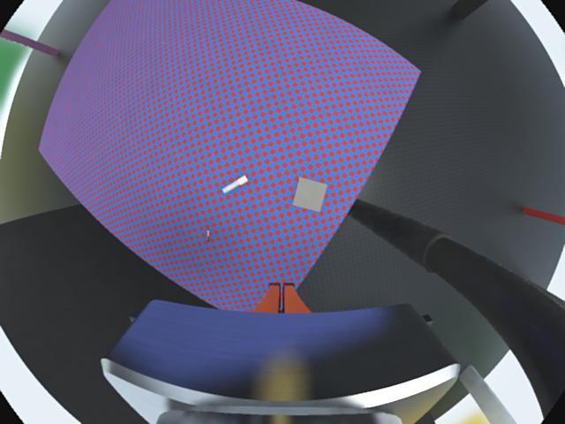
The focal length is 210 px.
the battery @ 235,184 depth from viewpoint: 322mm
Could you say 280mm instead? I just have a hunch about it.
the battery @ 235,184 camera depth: 322mm
